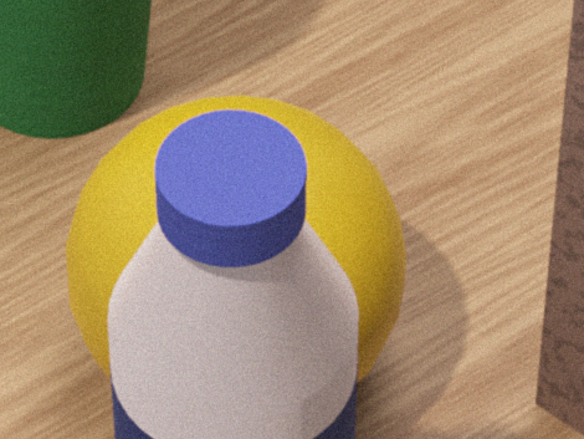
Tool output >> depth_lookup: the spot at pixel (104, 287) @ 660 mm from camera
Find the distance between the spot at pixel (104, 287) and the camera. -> The depth of the spot at pixel (104, 287) is 660 mm.
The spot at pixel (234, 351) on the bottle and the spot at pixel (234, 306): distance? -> Measured point to point, the spot at pixel (234, 351) on the bottle and the spot at pixel (234, 306) are 8 mm apart.
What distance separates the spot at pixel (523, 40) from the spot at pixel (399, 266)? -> Measured in 3D, the distance from the spot at pixel (523, 40) to the spot at pixel (399, 266) is 104 mm.
